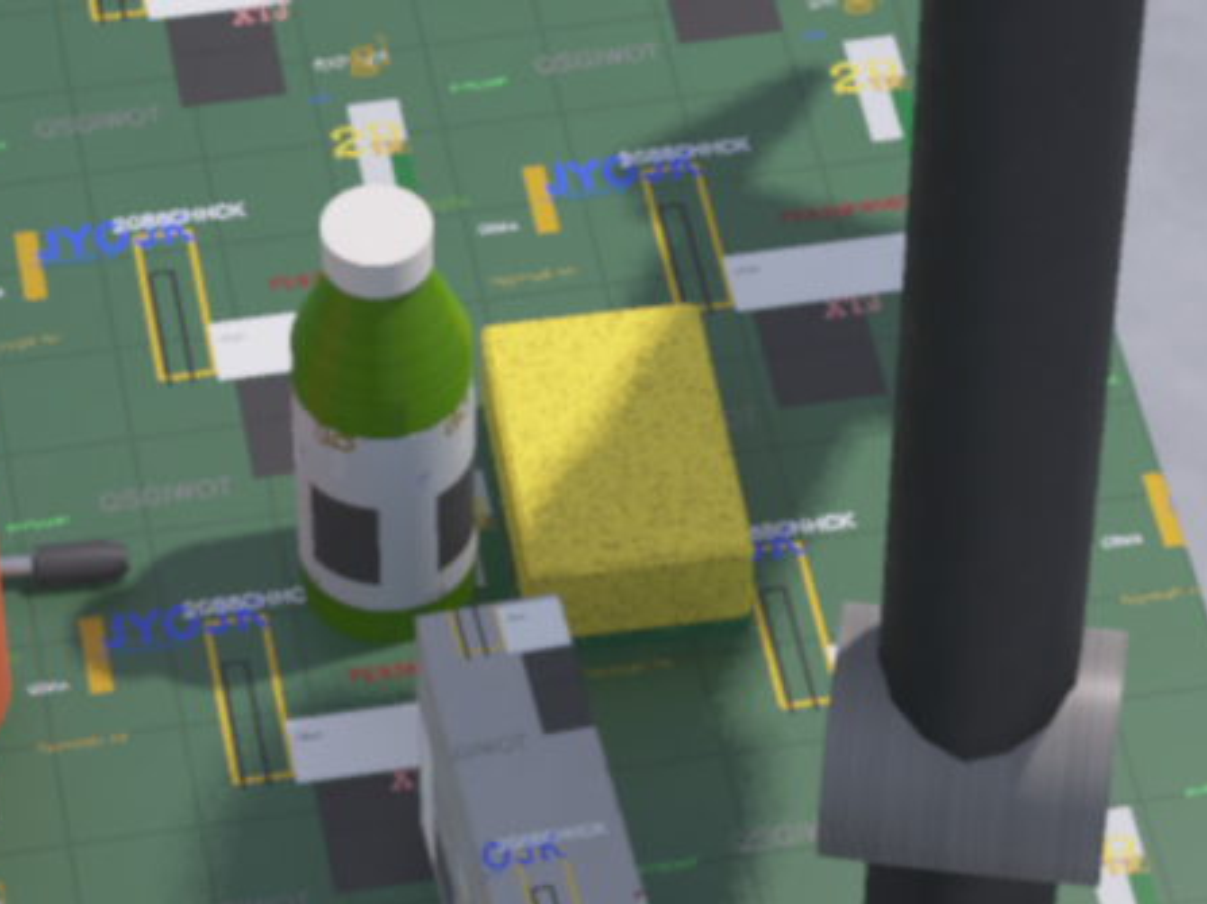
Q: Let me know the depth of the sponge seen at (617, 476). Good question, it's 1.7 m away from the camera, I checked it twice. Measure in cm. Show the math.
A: Distance from the camera ≈ 170.0 cm (from the question)
No estimate is needed, so the answer is 170.0 cm.
